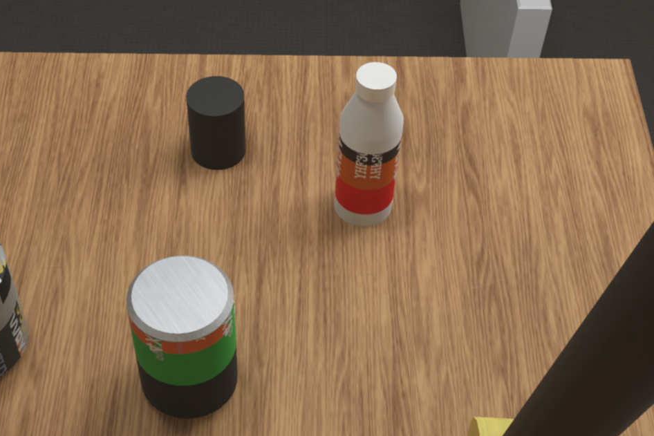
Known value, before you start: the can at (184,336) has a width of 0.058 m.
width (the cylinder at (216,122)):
0.039 m
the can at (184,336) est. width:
0.058 m
